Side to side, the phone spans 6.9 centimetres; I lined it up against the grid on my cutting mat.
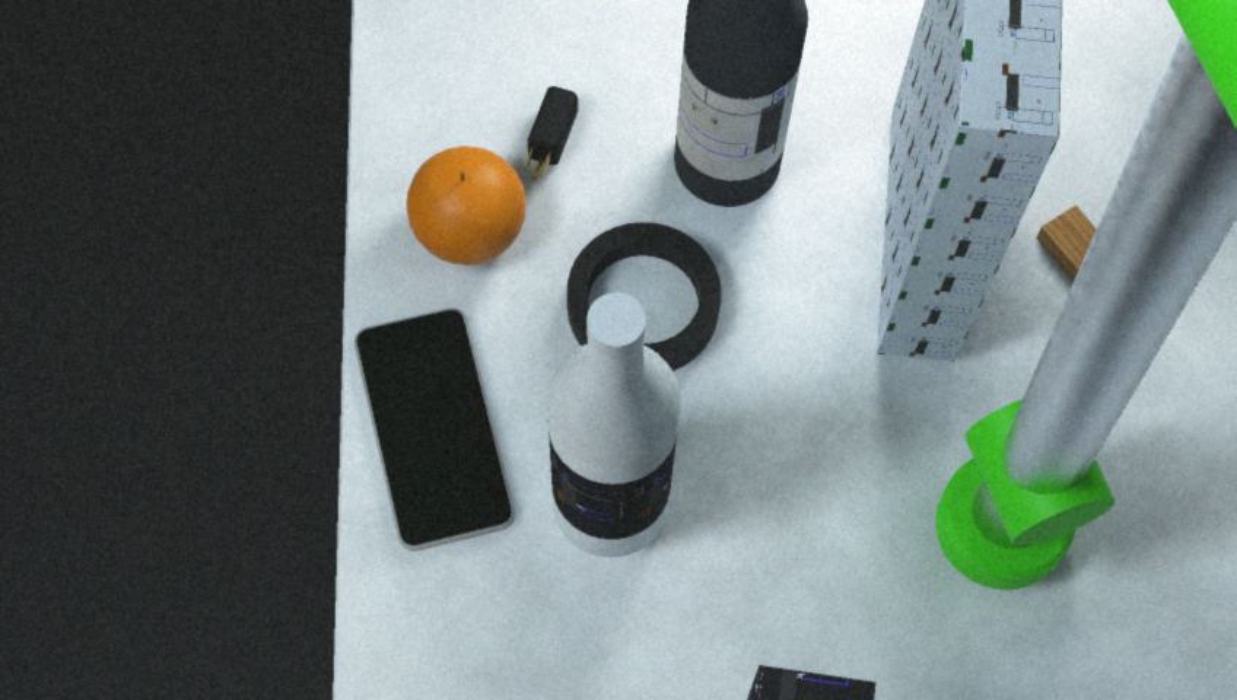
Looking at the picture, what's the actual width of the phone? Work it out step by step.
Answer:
Real size = 6.9 cm (from the question)
There's nothing to calculate: the width is 6.9 cm.
